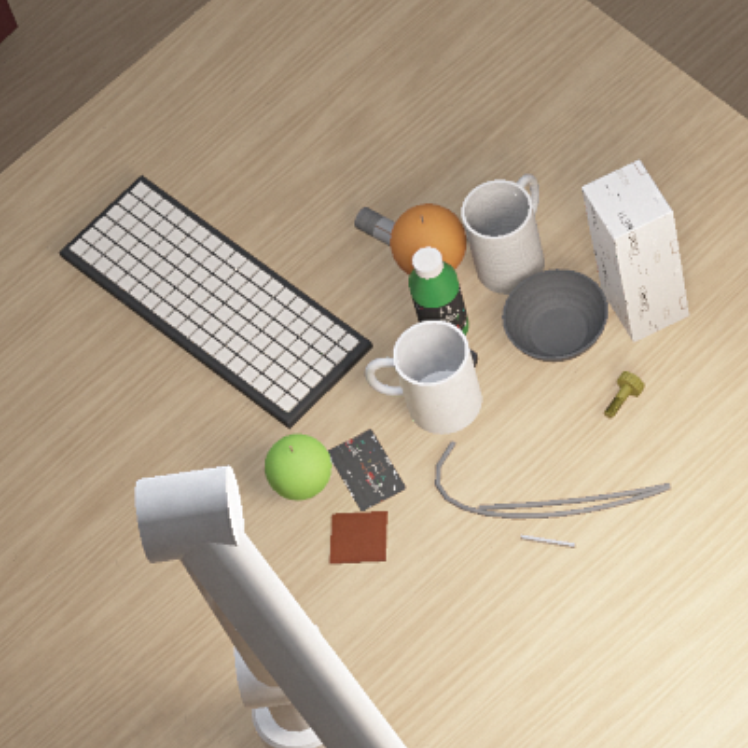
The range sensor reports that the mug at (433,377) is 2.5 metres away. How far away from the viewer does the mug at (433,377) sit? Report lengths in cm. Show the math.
Distance from the camera: about 250.0 cm (from the question)
Answer: 250.0 cm
